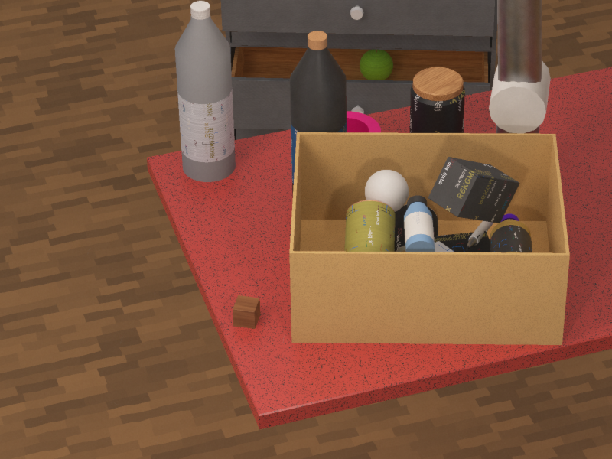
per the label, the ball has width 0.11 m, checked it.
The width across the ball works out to 0.11 m.
